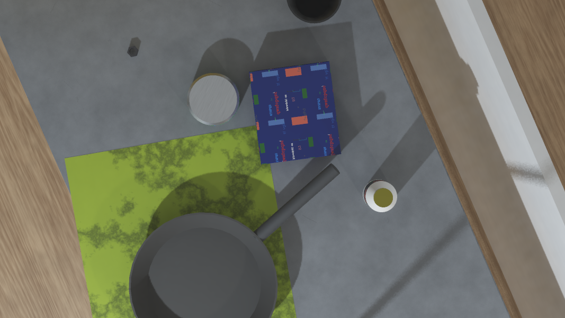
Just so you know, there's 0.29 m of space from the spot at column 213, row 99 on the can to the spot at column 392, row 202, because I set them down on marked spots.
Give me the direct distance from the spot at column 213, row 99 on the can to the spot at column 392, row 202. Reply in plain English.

The distance from the spot at column 213, row 99 on the can to the spot at column 392, row 202 is 0.29 m.

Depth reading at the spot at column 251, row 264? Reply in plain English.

Relative to the camera, the spot at column 251, row 264 sits at a depth of 2.22 m.

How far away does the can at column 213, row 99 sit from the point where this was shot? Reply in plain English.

Seen from the camera, the can at column 213, row 99 lies at a depth of 2.18 m.

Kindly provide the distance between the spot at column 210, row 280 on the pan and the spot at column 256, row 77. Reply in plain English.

Between the spot at column 210, row 280 on the pan and the spot at column 256, row 77, the distance is 0.3 m.

